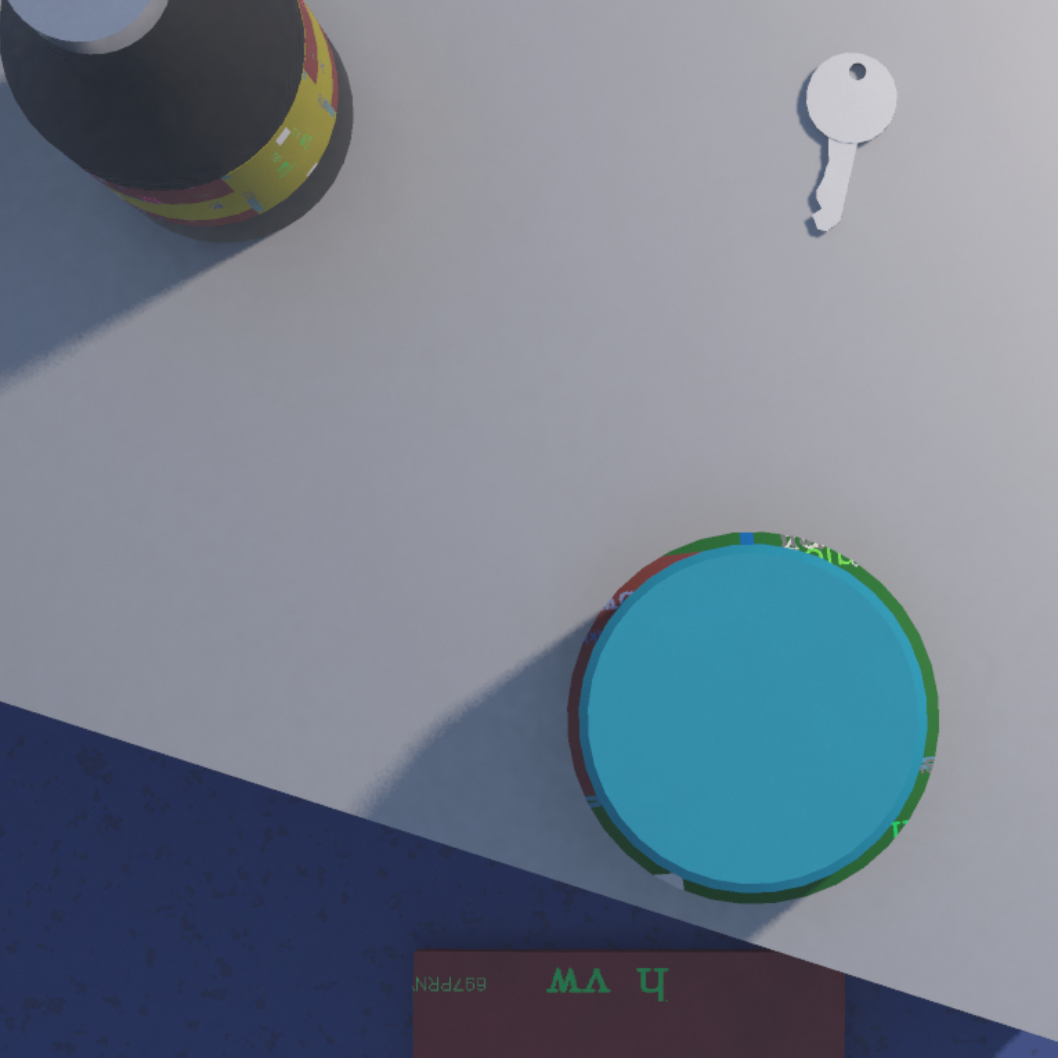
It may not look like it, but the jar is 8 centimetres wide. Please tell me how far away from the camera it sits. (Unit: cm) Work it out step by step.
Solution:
True size ≈ 8.0 cm (as stated)
Endpoints: (567, 718), (938, 718)
Apparent size = 938 − 567 = 371 px
Focal length ≈ 4660 px
Depth = focal length × true size ÷ apparent size = 4660 × 8.0 ÷ 371 = 100.5 cm
